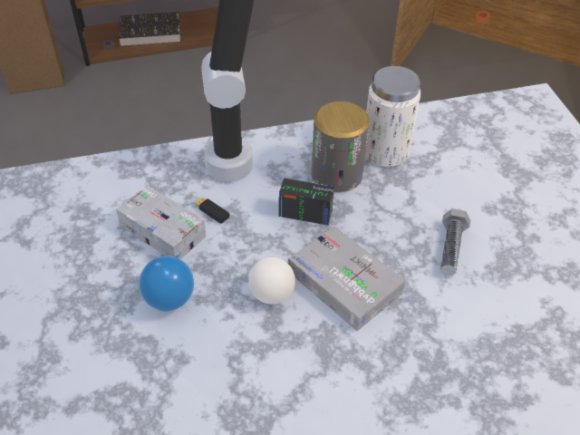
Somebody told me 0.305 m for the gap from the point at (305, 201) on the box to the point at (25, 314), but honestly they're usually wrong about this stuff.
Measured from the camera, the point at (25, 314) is 0.851 m away.
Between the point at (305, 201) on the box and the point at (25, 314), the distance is 0.382 m.
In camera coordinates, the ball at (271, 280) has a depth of 0.828 m.
